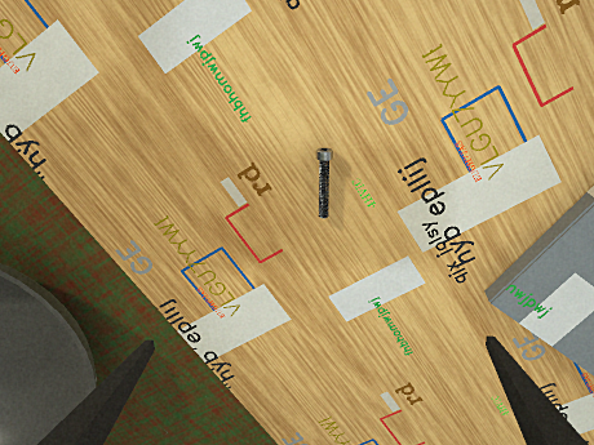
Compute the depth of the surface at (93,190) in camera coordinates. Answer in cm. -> roughly 23.3 cm
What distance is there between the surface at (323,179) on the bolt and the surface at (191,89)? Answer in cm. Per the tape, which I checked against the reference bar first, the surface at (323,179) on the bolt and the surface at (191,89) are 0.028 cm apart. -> That 0.028 cm doesn't fit this picture. I'd estimate 7.1 cm.
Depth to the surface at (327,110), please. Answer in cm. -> roughly 20.1 cm
